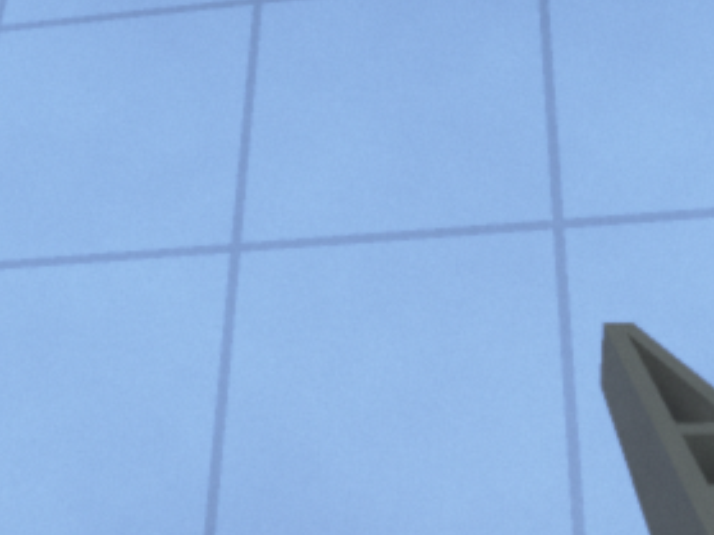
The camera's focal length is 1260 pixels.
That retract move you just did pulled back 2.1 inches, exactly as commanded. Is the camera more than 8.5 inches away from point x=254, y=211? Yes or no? No.
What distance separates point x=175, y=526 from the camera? 6.2 inches.
